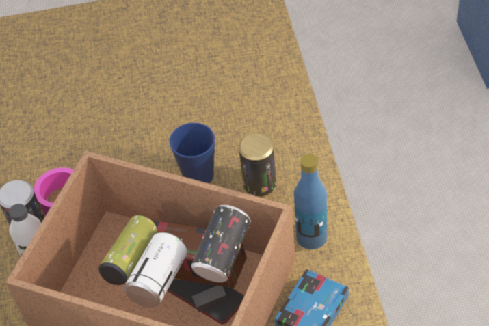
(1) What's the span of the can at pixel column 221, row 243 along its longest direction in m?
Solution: About 0.13 metres
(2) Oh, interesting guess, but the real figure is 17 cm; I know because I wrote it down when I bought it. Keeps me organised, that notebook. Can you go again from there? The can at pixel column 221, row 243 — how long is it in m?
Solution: 0.17 metres
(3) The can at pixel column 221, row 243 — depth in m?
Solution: About 2.2 metres
